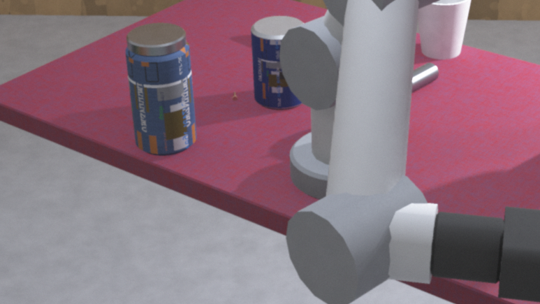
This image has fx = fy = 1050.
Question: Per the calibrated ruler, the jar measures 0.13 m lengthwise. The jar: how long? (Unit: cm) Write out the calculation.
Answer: Physical size = 13.0 cm (from the question)
Answer: 13.0 cm
